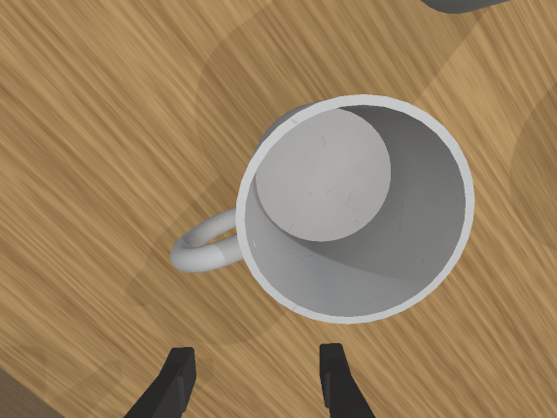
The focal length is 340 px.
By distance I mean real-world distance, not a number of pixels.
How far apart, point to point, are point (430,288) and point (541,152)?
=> 12.8 cm
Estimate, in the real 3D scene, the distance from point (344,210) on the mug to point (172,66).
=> 11.7 cm
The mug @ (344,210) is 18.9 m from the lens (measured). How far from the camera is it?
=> Roughly 18.9 cm. The 18.9 m figure must have the wrong number or unit.
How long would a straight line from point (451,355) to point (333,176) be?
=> 14.8 cm
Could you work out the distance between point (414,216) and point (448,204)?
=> 2.7 cm
